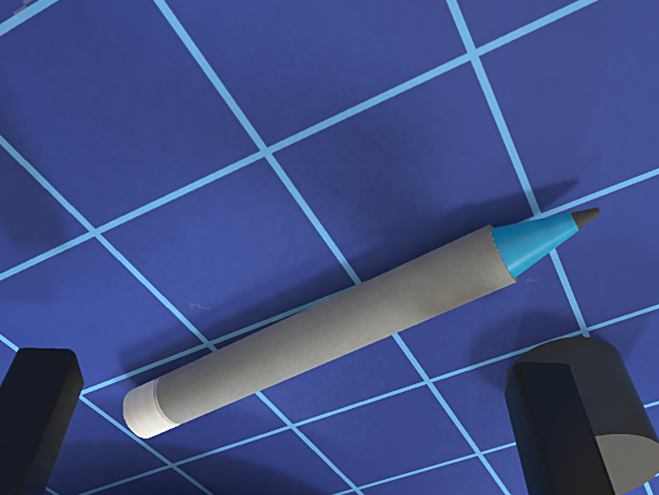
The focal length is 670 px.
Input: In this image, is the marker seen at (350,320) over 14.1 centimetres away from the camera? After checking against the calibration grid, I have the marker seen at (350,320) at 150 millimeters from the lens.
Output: yes
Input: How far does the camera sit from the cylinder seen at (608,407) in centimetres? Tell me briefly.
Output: The depth is 15.8 centimetres.
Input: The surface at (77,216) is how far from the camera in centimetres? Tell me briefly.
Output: That's 14.2 centimetres.
